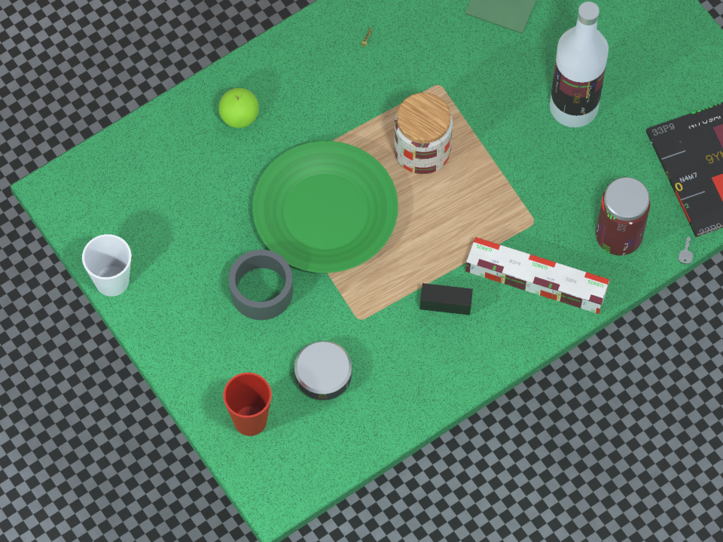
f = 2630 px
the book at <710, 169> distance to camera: 4 m
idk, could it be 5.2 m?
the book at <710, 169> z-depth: 4 m
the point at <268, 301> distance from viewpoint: 3.9 m
